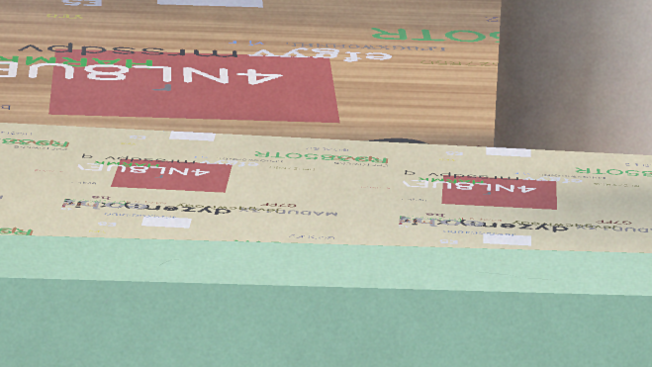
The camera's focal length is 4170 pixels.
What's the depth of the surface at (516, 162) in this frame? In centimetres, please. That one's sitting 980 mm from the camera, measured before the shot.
Measured from the camera, the surface at (516, 162) is 98 cm away.
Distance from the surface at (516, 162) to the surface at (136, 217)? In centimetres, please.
Measured in 3D, the distance from the surface at (136, 217) to the surface at (516, 162) is 10.5 cm.
